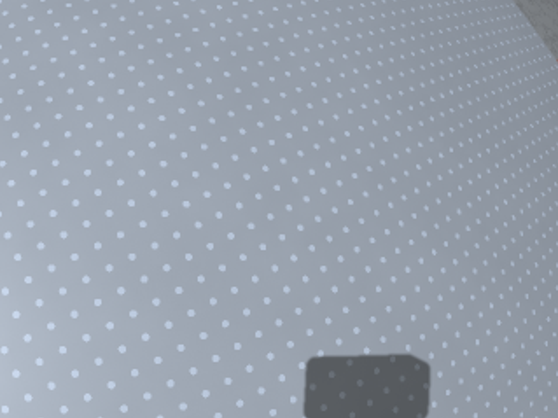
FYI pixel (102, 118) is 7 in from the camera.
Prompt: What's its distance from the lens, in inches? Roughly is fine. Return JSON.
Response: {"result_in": 7}

